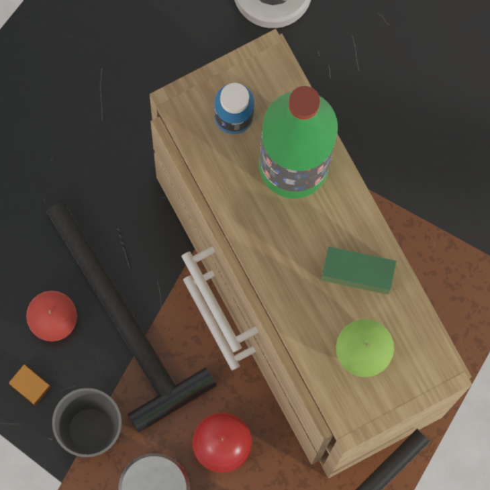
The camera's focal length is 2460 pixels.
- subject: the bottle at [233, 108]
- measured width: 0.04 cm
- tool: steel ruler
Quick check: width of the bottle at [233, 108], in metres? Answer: It looks closer to 0.04 meters, so I'd double-check that 0.04 cm.
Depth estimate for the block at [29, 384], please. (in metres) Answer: 2.97 meters
